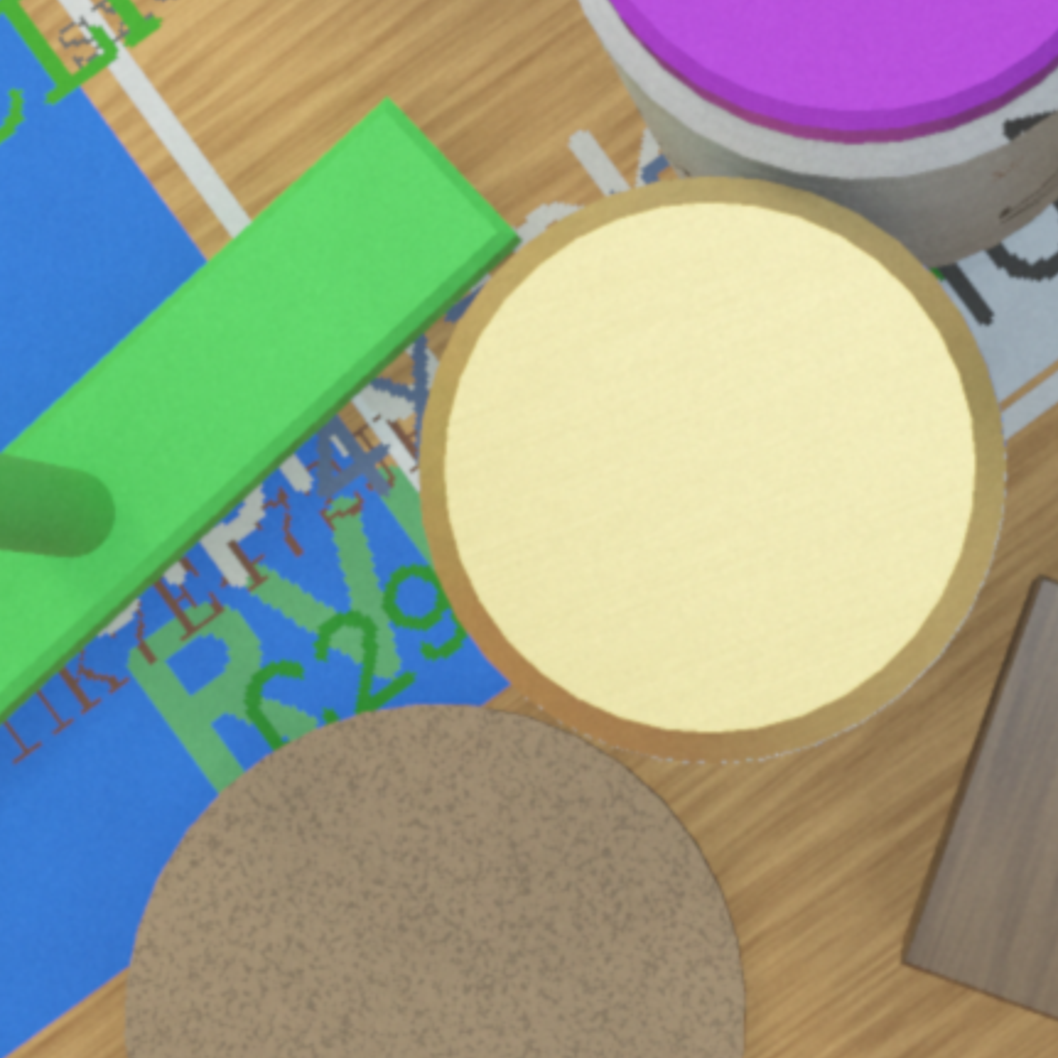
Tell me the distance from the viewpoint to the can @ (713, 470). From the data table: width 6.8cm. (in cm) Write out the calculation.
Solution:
True span = 6.8 cm (given)
Edges: (505, 677), (920, 262)
Span in pixels = sqrt((920 - 505)**2 + (677 - 262)**2) = 587 px
Focal length ~ 3200 px
Distance from the camera = focal length * true span / span in pixels = 3200 * 6.8 / 587 = 37.1 cm
